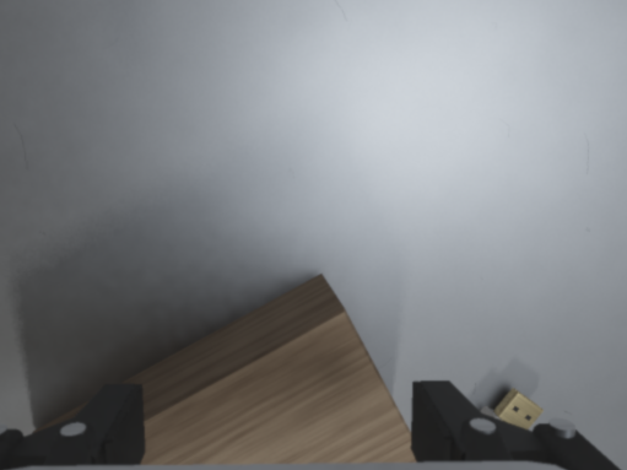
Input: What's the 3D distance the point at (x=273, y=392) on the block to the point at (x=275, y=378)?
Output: 0.004 meters
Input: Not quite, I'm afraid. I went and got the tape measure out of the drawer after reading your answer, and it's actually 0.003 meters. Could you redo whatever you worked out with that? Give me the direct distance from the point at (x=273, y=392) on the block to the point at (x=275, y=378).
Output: 0.003 meters
